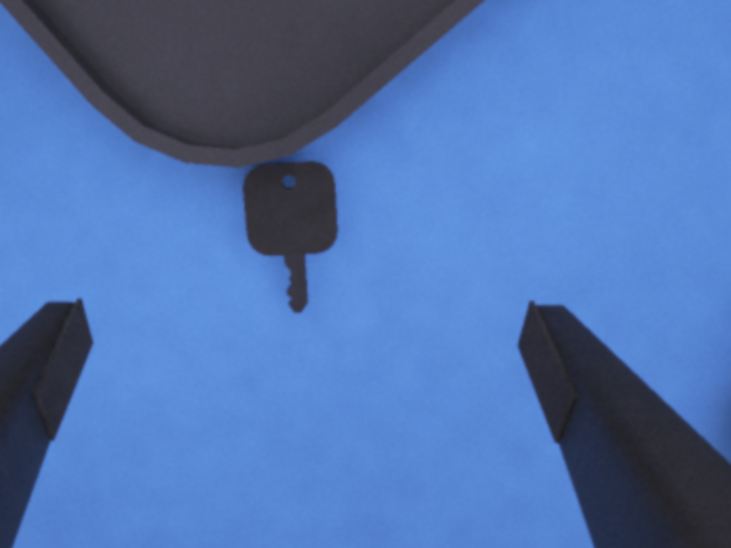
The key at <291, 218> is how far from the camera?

About 18.4 cm.

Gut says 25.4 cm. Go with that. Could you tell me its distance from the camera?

About 18.4 cm.

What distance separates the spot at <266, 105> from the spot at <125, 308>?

About 7.6 cm.

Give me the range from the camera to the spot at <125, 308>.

About 19.2 cm.

